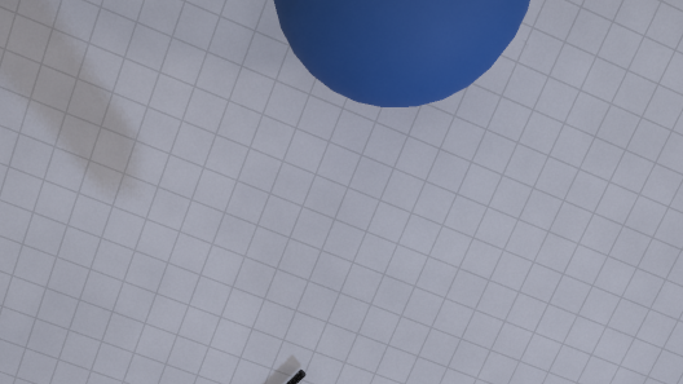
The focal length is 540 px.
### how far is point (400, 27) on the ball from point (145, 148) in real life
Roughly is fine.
Approximately 10 cm.

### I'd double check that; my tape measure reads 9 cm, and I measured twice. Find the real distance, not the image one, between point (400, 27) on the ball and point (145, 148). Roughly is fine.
9 cm.

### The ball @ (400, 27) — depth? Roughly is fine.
Approximately 10 cm.

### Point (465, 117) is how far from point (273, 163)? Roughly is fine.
Approximately 6 cm.

